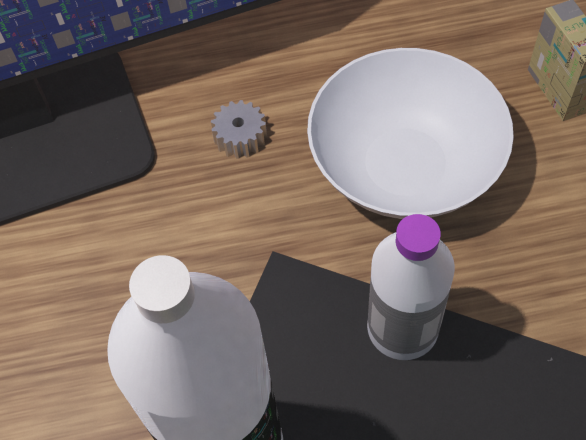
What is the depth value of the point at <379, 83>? 83.3 centimeters
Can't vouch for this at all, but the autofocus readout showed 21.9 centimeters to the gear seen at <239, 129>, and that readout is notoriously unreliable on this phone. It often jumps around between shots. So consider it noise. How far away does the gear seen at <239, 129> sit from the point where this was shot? 82.6 centimeters
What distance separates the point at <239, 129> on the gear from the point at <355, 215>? 13.8 centimeters
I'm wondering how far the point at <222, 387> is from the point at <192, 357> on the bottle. 3 centimeters
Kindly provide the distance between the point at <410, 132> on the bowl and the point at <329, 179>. 12.8 centimeters
